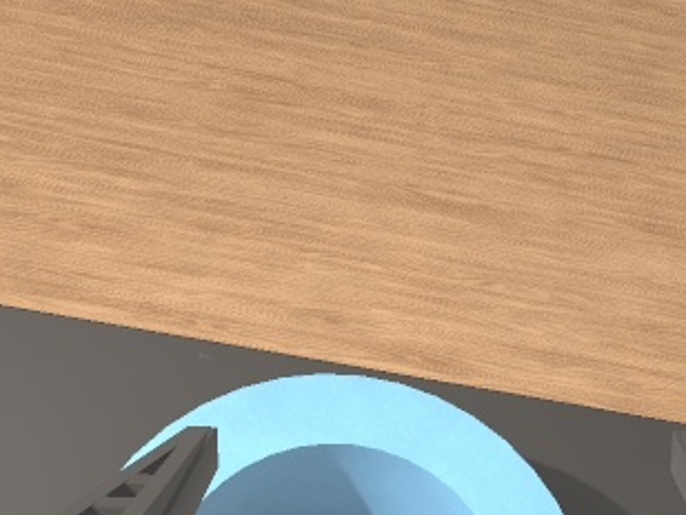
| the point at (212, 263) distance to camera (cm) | 139 |
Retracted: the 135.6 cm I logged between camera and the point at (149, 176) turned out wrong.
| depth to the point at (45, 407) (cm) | 30.2 |
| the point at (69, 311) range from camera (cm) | 132.1 |
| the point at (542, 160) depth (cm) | 157.9 |
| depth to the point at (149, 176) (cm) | 147.8 |
